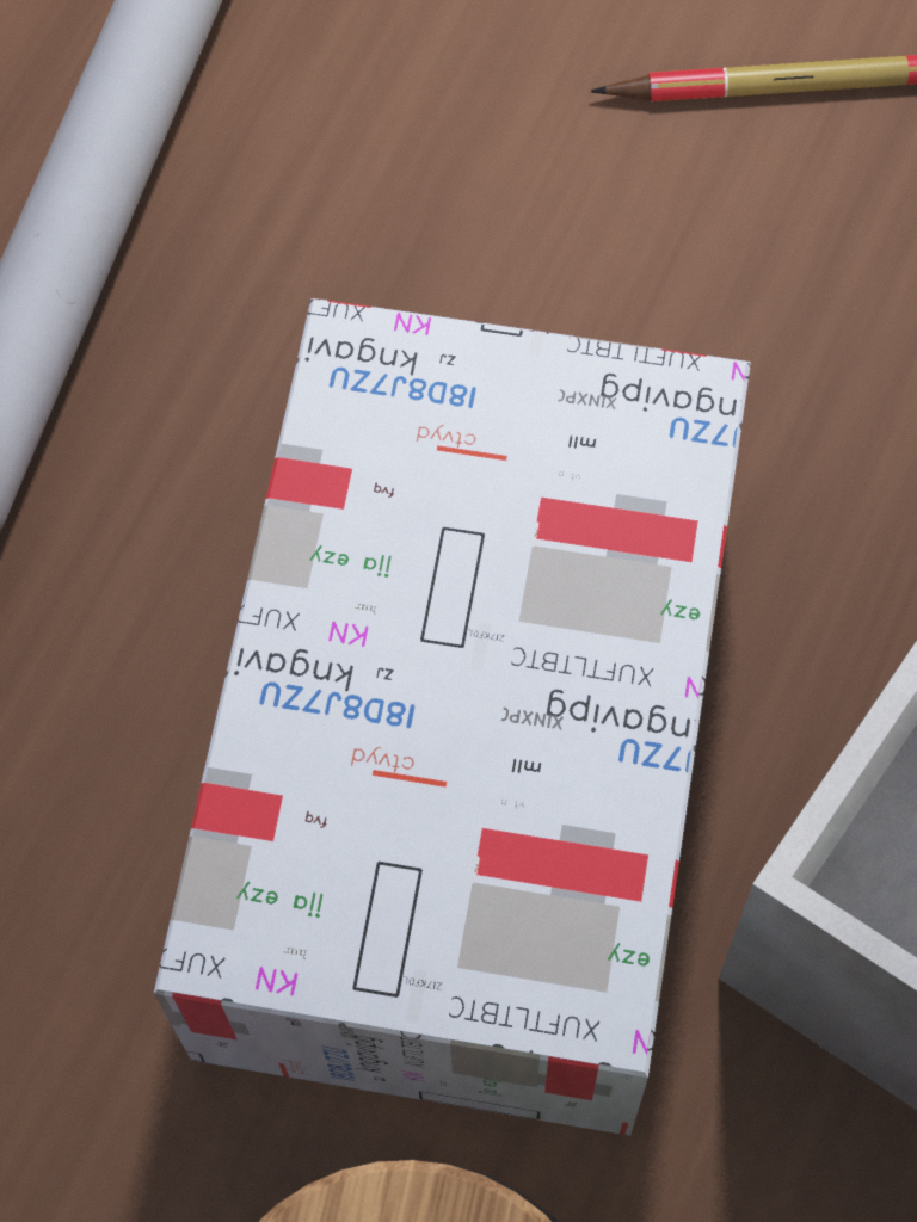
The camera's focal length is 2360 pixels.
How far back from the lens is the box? 47.6 centimeters.
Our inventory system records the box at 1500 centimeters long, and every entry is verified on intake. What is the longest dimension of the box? I think there's been a mix-up: it looks like 16.6 centimeters, not 1500 centimeters.
